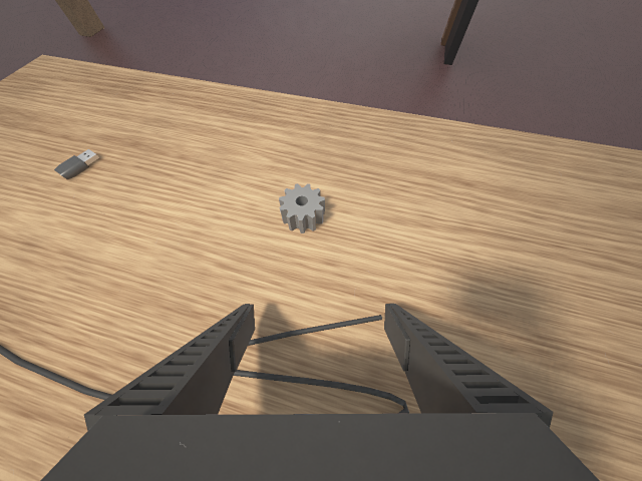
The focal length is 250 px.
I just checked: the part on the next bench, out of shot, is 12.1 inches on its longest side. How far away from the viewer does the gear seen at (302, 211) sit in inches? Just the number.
7.1

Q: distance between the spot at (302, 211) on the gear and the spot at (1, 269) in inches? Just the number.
8.7

